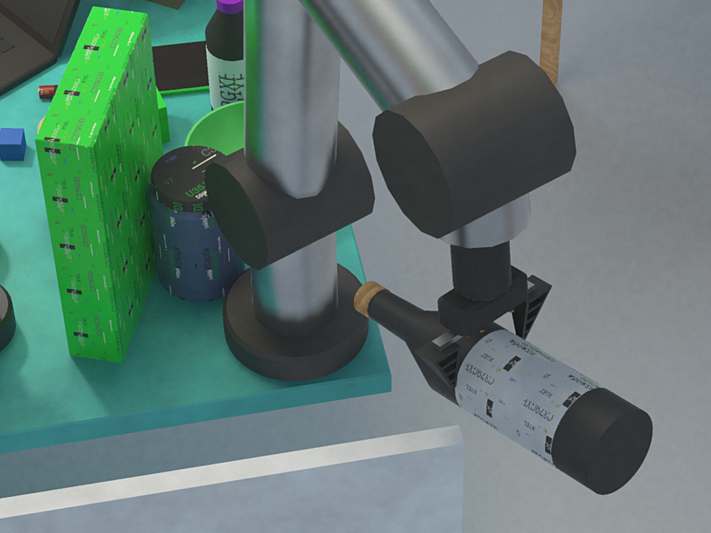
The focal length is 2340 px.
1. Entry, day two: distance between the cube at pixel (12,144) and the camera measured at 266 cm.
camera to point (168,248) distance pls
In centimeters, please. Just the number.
247
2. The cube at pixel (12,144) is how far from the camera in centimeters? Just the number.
266
